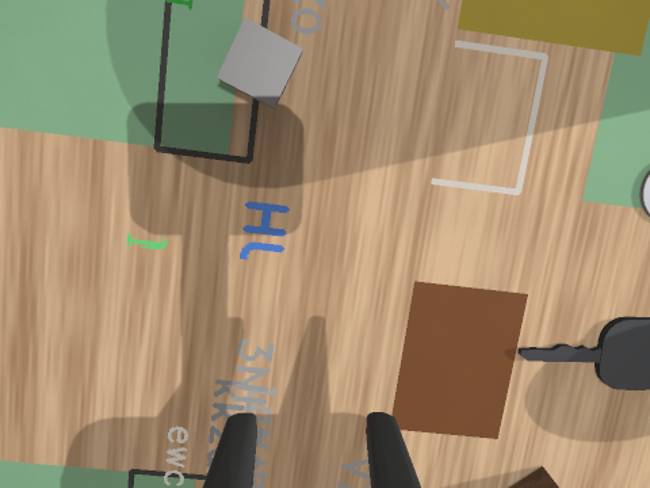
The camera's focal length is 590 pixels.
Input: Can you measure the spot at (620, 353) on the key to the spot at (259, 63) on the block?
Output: roughly 16.1 centimetres
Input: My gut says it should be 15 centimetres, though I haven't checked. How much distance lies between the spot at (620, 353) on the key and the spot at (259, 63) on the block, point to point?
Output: roughly 16.1 centimetres
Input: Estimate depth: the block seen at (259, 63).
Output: roughly 16.9 centimetres
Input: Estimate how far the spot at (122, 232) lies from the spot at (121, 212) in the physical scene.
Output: roughly 0.7 centimetres
